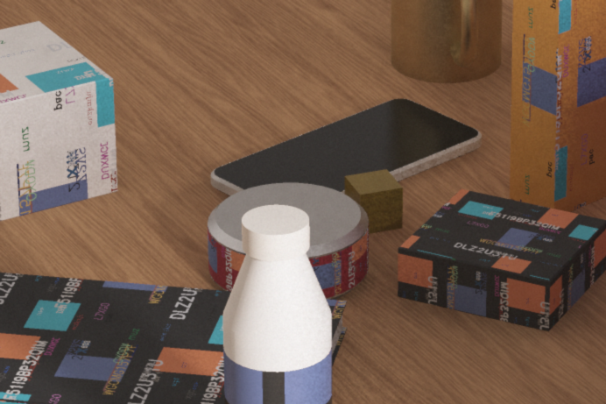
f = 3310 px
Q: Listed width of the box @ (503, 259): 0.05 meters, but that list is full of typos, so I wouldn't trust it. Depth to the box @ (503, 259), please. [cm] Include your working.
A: Physical span ≈ 10.3 cm
Edges: (408, 239), (597, 280)
Span in the image = √((597 − 408)² + (280 − 239)²) = 193 px
Depth = focal length × physical span / span in the image = 3310 × 10.3 / 193 = 176.6 cm
